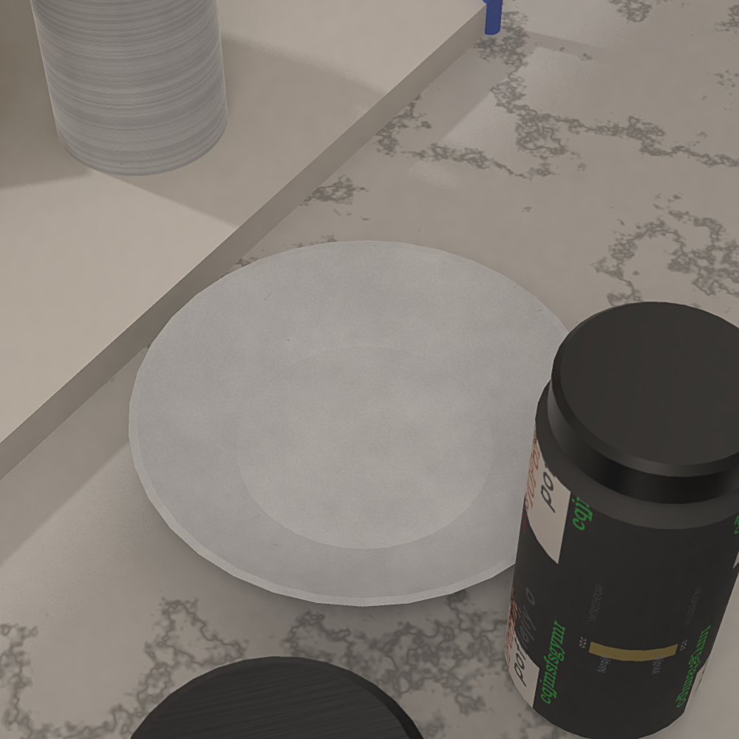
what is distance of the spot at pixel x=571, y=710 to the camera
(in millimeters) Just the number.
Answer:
434
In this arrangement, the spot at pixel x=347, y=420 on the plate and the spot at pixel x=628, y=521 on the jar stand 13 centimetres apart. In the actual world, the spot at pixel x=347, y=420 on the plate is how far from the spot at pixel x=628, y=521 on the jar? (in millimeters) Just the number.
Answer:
130
